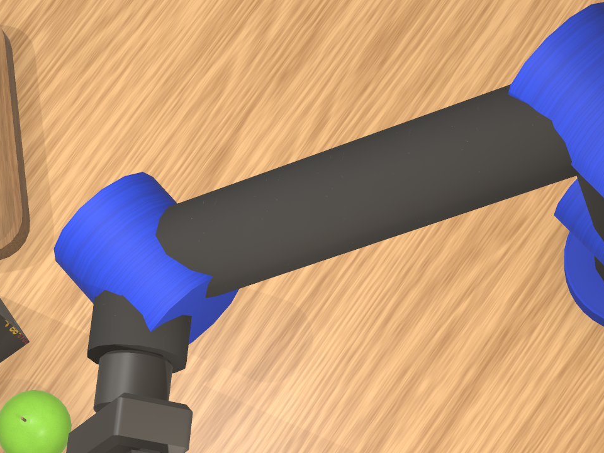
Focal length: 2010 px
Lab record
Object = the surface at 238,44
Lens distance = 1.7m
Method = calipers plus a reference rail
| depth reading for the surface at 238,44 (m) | 1.7 |
